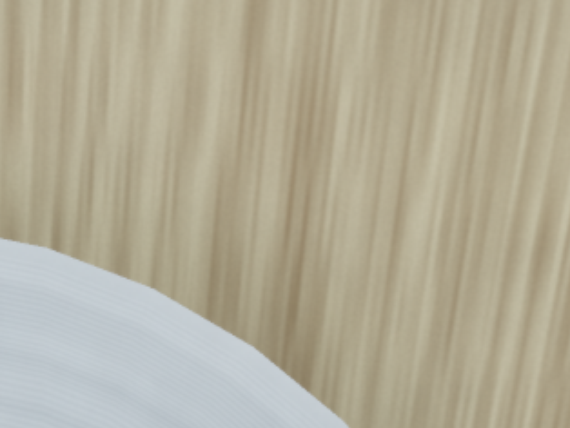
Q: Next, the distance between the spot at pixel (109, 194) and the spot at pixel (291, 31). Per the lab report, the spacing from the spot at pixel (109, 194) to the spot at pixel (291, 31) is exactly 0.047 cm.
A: I think there's been a mix-up: it looks like 0.047 meters, not 0.047 cm.
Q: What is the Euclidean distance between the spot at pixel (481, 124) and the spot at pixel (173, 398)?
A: 0.075 meters
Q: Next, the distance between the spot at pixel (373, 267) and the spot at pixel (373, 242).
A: 0.005 meters
